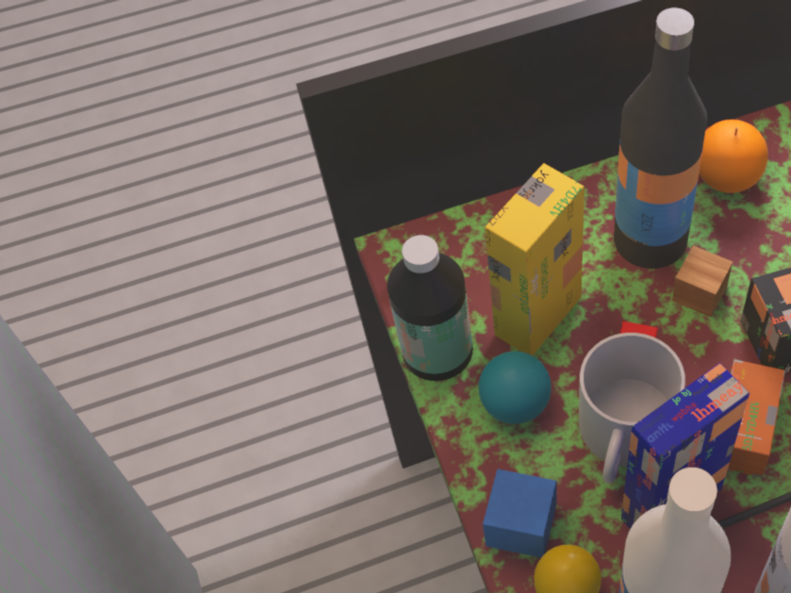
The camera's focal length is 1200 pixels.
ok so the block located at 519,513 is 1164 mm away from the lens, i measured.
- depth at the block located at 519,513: 1164 mm
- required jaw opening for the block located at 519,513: 64 mm
